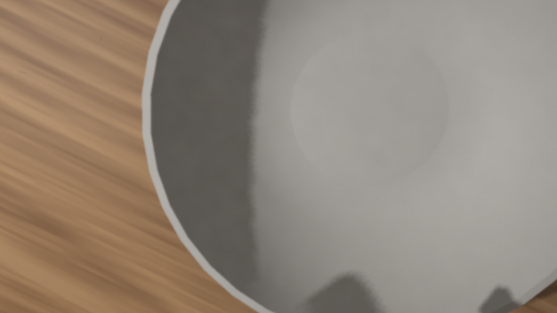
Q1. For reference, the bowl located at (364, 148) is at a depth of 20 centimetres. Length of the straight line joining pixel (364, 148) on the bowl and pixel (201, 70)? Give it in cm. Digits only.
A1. 7.2

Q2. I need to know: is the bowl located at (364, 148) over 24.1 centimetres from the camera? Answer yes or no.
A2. no

